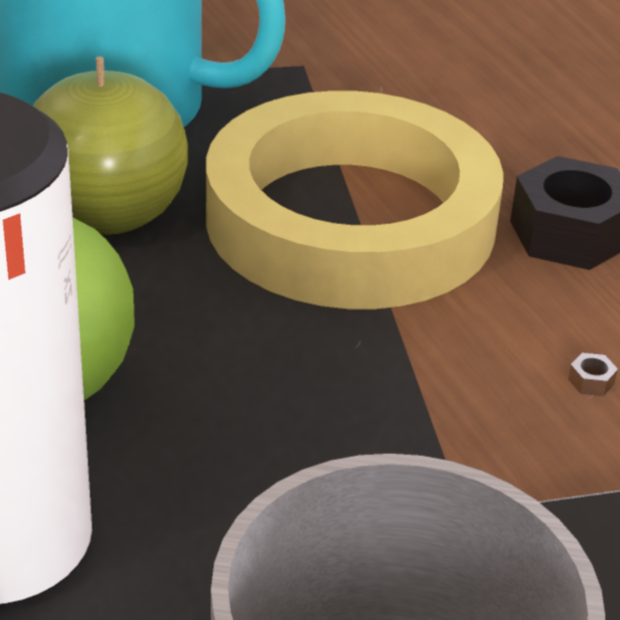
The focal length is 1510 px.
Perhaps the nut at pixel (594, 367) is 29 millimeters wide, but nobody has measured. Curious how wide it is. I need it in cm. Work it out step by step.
Distance ≈ 48.1 cm
Edge pixels: (569, 371), (615, 377)
Span in the image = √((615 − 569)² + (377 − 371)²) = 46 px
Real span = distance × span in the image ÷ focal length = 48.1 × 46 ÷ 1510 = 1.5 cm
